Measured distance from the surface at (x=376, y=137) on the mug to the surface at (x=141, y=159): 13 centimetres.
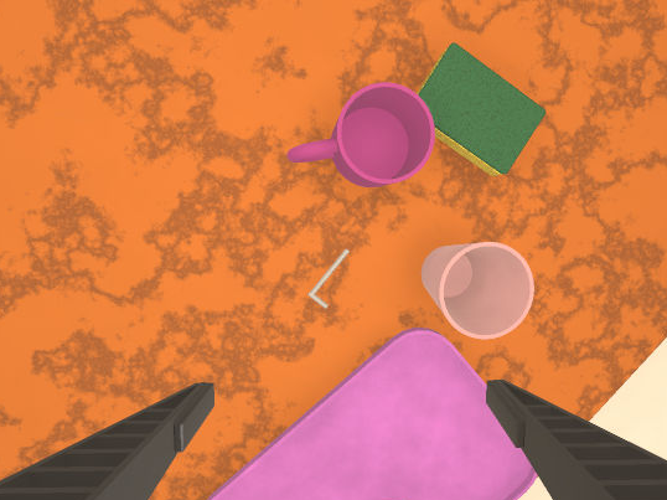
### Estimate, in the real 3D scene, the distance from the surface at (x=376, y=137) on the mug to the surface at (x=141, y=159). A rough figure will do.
13 centimetres.

